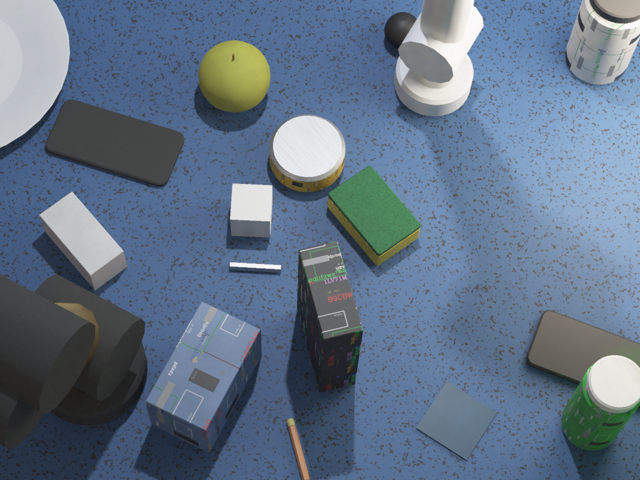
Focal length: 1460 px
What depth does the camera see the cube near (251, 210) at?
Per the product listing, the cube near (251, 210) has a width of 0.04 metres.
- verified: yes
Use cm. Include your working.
Actual size ≈ 4.0 cm (your figure)
Edge pixels: (231, 209), (271, 211)
Size in the image = √((271 - 231)² + (211 - 209)²) = 40 px
Depth = focal length · actual size / size in the image = 1460 · 4.0 / 40 = 146.0 cm
